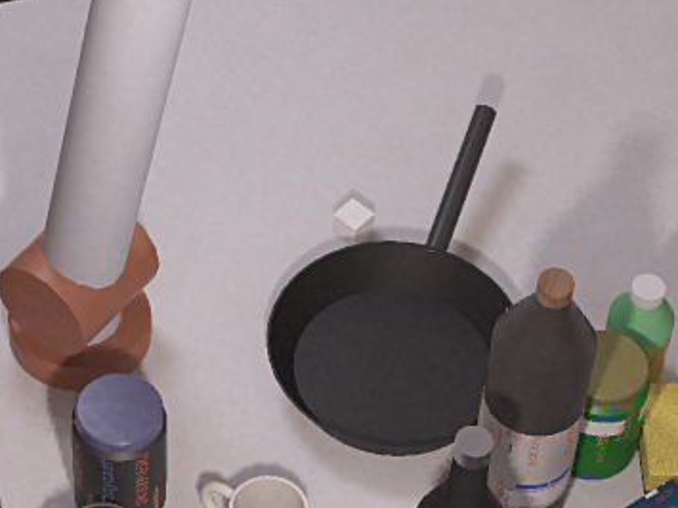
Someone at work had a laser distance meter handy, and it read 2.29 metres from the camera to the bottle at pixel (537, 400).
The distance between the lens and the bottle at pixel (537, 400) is 2.29 metres.
